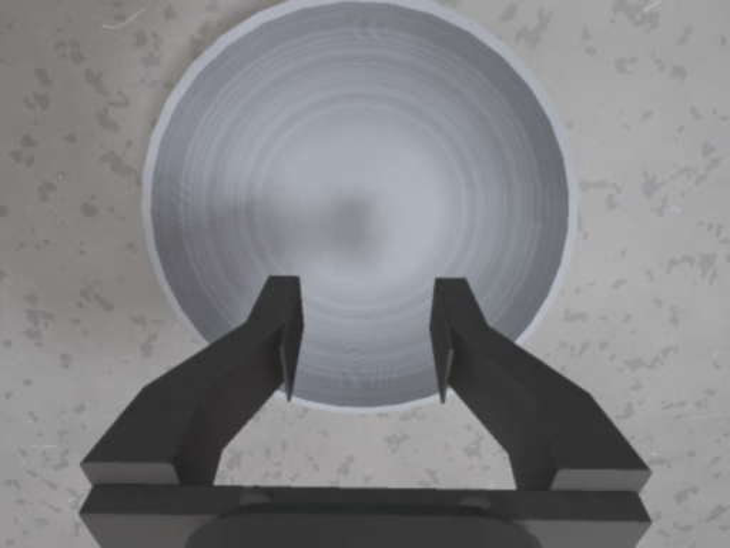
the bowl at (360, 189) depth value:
18.5 centimetres.
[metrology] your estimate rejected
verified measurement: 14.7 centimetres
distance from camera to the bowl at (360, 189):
14.7 centimetres.
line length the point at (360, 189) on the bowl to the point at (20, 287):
12.9 centimetres.
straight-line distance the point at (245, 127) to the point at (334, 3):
4.4 centimetres.
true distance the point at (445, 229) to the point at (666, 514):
17 centimetres.
